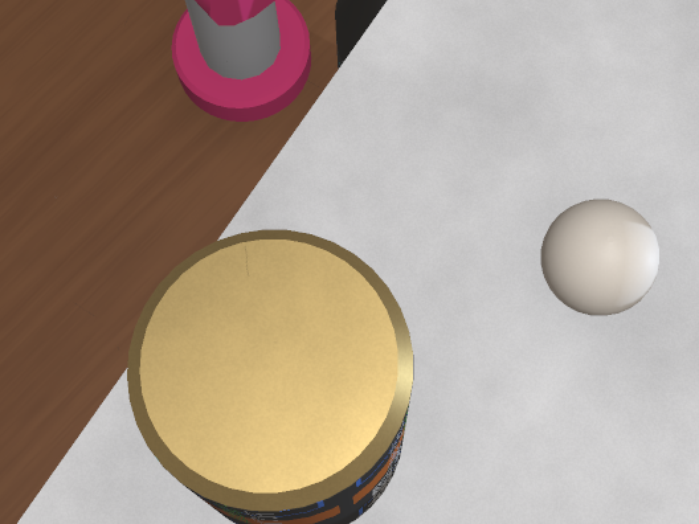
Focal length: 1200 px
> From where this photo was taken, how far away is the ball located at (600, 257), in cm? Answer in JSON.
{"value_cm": 38.8}
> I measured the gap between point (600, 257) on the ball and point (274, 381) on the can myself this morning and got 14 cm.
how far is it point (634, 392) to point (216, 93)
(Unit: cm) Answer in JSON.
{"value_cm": 64.8}
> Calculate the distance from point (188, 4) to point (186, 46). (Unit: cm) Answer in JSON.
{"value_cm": 10}
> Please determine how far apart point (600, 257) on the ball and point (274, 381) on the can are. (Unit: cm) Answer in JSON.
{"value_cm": 14}
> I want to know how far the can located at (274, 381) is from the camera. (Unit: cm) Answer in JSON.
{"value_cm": 32}
